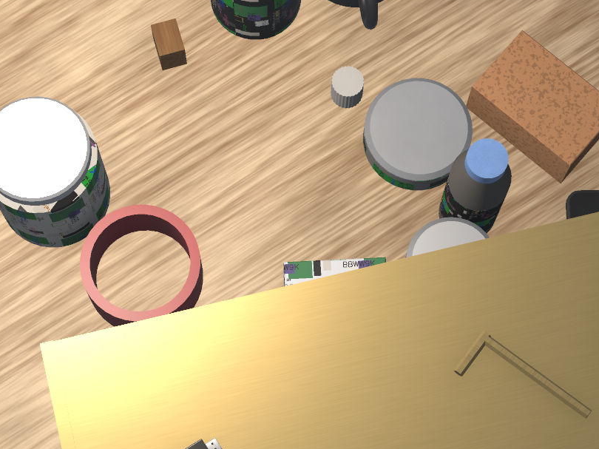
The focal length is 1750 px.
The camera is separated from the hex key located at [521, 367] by 102.1 cm.
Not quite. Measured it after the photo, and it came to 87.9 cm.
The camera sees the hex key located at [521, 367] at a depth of 87.9 cm.
